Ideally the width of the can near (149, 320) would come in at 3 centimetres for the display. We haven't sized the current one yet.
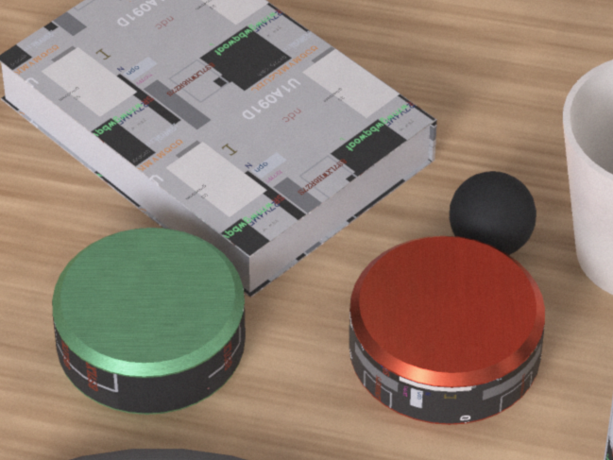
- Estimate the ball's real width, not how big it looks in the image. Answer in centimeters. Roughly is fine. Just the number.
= 4
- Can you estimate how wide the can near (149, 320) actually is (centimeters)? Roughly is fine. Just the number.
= 8
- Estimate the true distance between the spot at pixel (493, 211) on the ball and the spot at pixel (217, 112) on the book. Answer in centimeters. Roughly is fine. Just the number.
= 14
